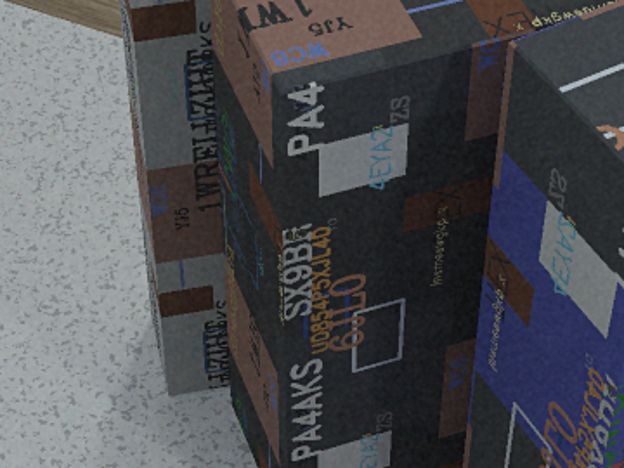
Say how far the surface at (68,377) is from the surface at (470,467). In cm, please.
16.4 cm.
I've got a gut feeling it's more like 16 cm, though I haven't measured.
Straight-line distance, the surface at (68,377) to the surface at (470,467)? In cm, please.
16.4 cm.
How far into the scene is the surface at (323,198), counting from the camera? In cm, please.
48 cm.
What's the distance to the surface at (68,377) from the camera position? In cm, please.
64.7 cm.
